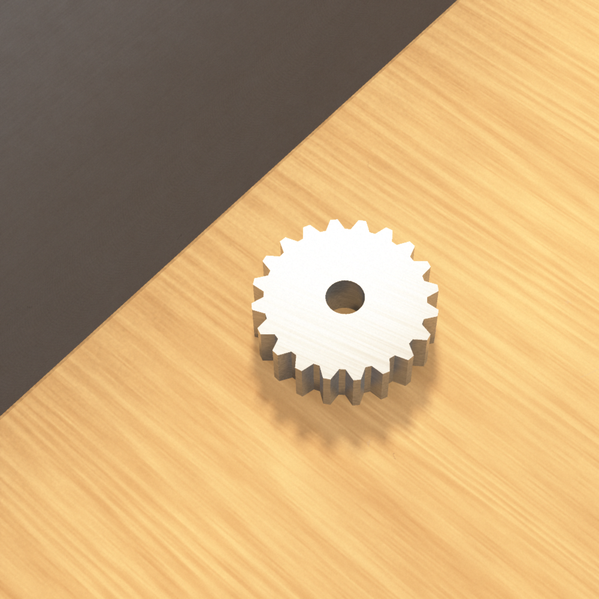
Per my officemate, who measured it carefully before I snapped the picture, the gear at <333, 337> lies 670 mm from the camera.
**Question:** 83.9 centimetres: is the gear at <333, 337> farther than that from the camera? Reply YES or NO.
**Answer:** NO

